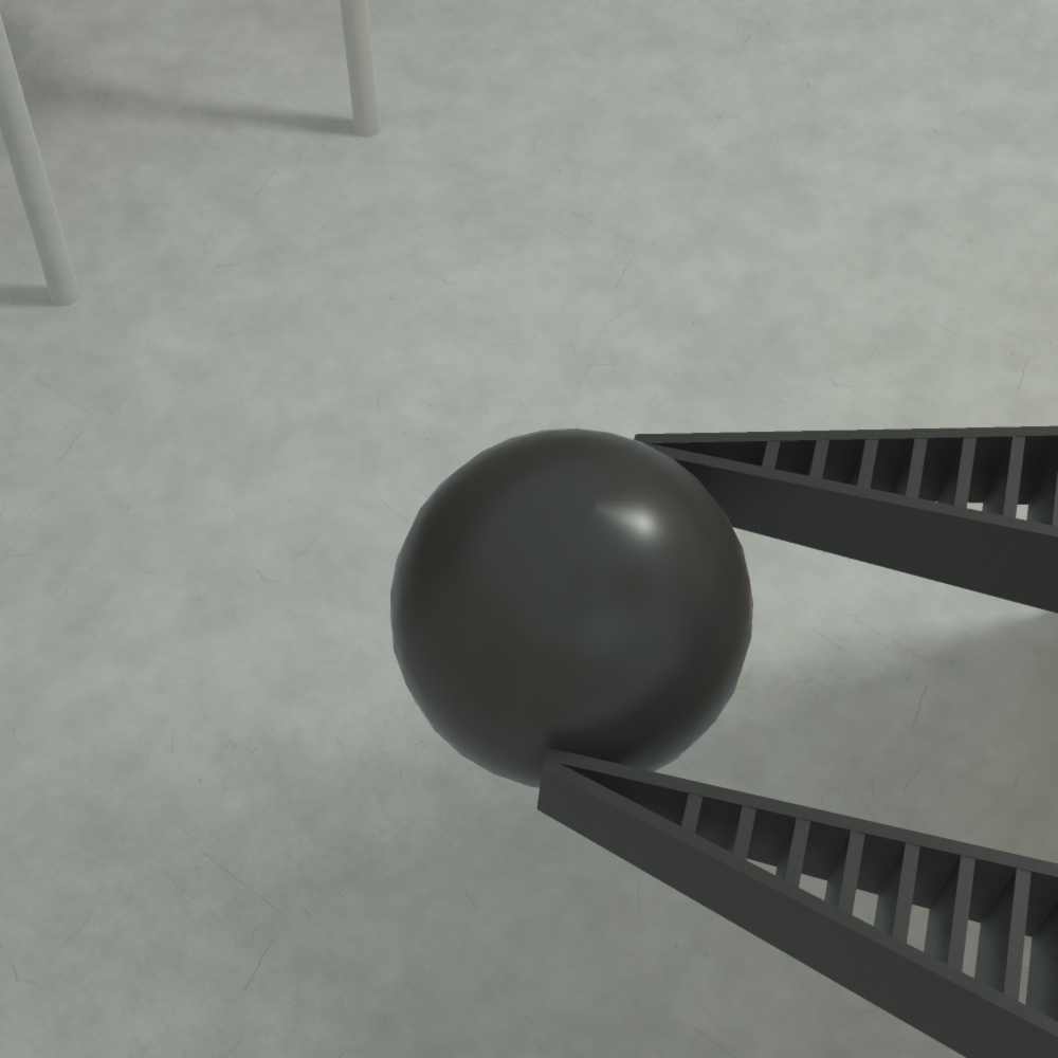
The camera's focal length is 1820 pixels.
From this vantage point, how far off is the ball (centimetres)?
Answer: 30 cm
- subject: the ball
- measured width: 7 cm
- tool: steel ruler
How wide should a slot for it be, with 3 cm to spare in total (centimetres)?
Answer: 10 cm
